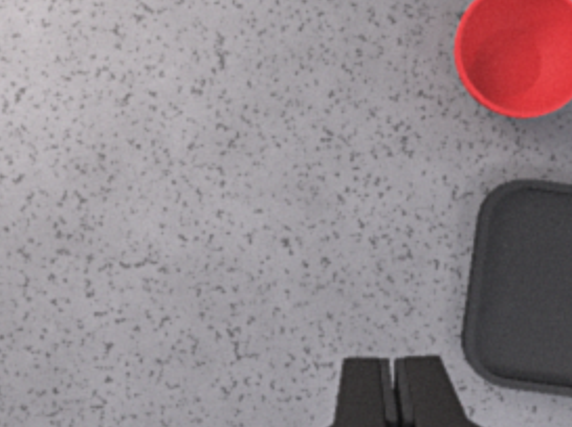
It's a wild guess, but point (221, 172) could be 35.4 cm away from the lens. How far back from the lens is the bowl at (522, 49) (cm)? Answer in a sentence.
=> The distance between the lens and the bowl at (522, 49) is 40.7 cm.
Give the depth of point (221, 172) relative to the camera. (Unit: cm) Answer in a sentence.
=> In camera coordinates, point (221, 172) has a depth of 42.6 cm.
